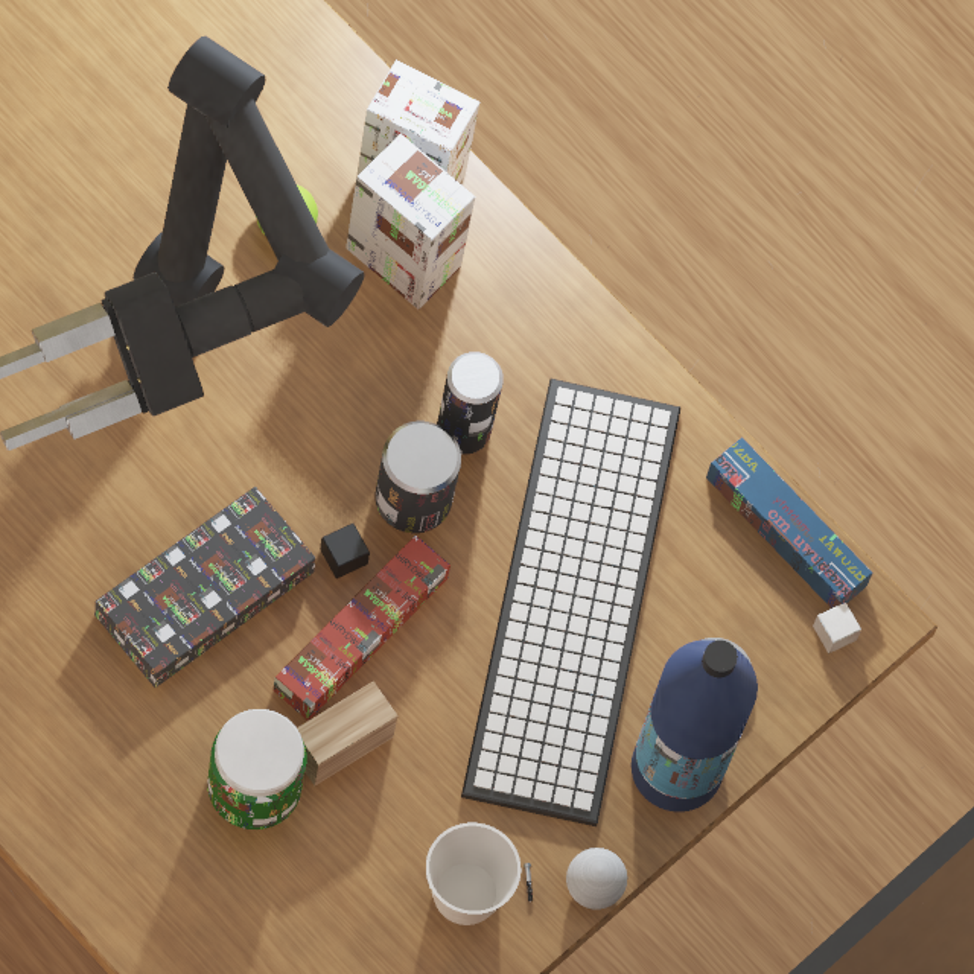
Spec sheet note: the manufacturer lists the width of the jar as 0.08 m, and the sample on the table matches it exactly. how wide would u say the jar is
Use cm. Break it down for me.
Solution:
Real size ≈ 8.0 cm (from the question)
No estimate is needed, so the answer is 8.0 cm.
